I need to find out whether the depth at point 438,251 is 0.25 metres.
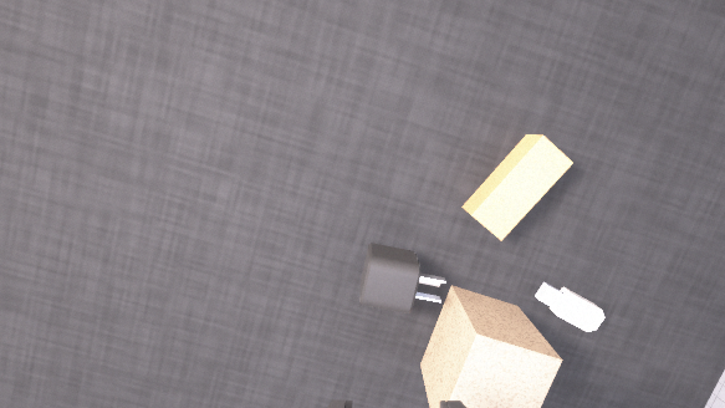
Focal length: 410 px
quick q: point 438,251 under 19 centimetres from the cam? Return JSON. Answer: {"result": false}
